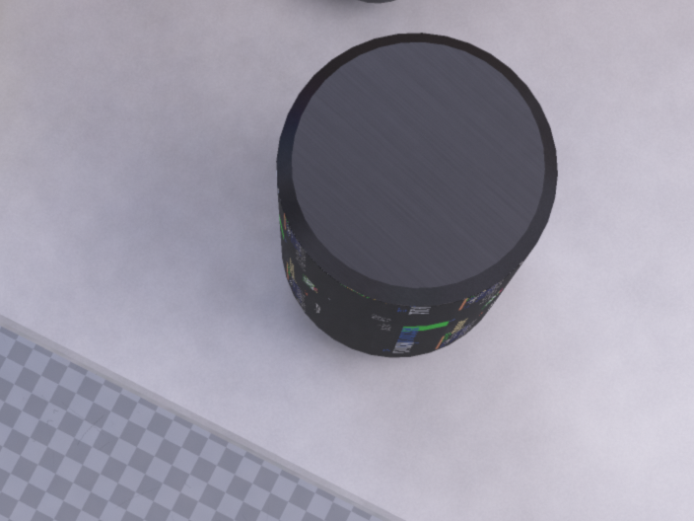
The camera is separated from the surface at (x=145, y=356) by 20.2 inches.
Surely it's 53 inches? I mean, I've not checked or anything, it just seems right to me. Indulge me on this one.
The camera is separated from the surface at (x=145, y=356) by 20.2 inches.
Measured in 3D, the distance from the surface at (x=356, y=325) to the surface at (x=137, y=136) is 4.5 inches.
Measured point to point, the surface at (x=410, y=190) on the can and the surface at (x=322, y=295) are 2 inches apart.
